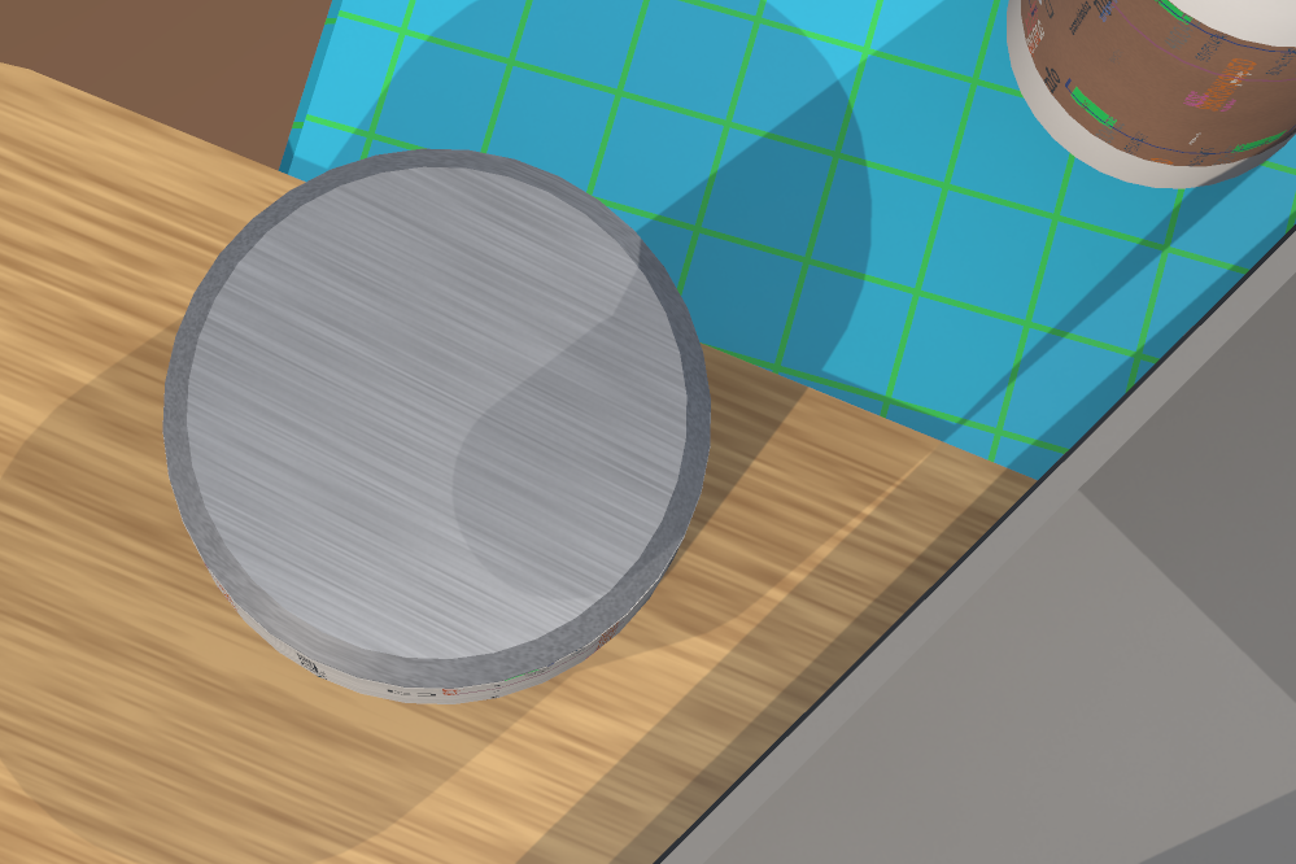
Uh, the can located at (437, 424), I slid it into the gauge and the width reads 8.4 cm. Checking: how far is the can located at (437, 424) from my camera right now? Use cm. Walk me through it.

True size = 8.4 cm, as given
Edge pixels: (200, 552), (680, 295)
Size in the image = √((680 - 200)² + (552 - 295)²) = 544 px
Focal length ≈ 3310 px
Distance = focal length × true size / size in the image = 3310 × 8.4 / 544 = 51.1 cm
